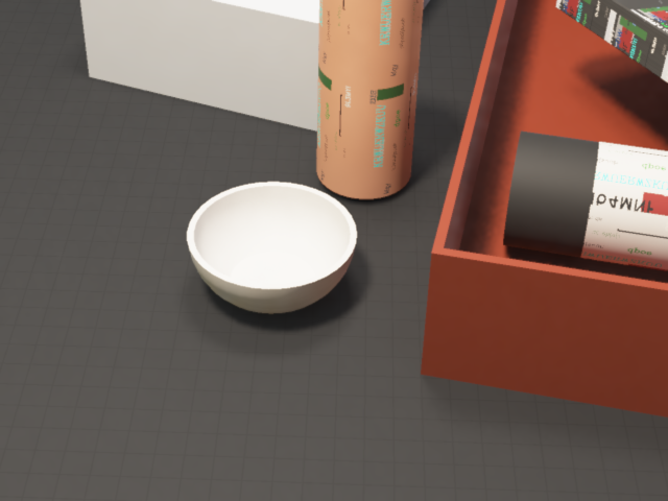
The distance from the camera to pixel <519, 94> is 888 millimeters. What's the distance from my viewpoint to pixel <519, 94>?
888 millimeters
